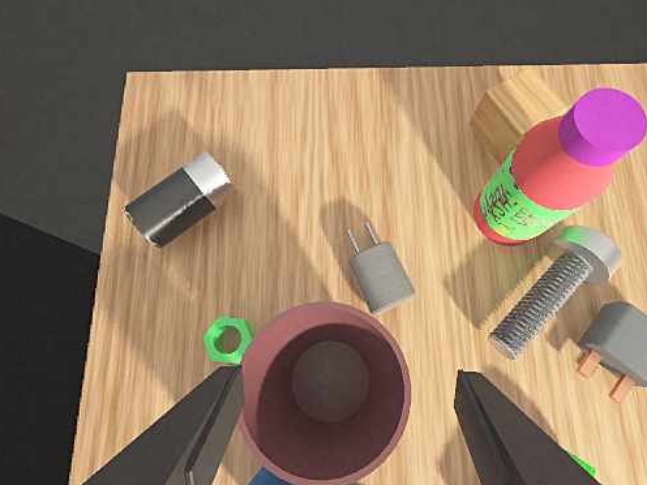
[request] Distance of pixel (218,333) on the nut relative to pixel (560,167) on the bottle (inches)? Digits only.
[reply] 8.1
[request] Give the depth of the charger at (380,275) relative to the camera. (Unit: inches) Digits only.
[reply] 9
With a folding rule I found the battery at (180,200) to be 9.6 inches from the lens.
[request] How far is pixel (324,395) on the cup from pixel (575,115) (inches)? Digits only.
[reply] 7.6
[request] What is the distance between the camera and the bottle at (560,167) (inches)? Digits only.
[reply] 6.8
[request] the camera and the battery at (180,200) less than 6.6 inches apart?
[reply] Nope
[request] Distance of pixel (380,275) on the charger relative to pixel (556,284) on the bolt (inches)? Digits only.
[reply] 4
